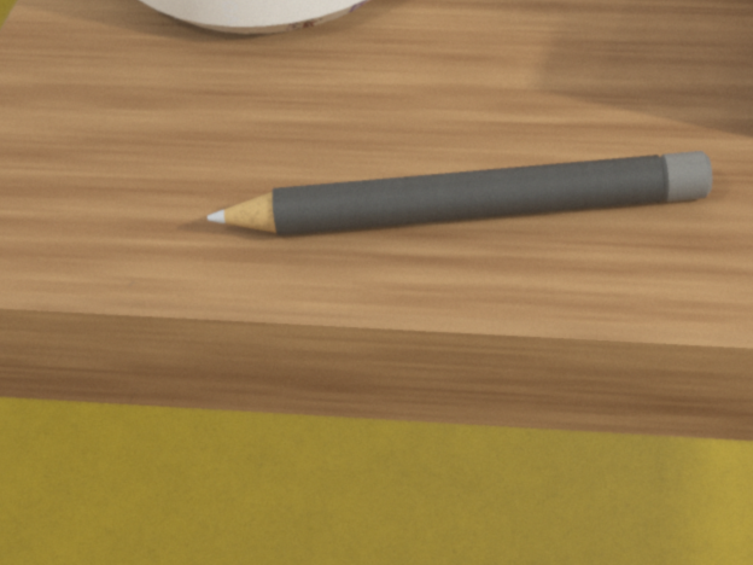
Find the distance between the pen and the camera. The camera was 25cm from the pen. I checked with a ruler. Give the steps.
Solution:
Depth = 25.0 cm, as given
So the depth is 25.0 cm.
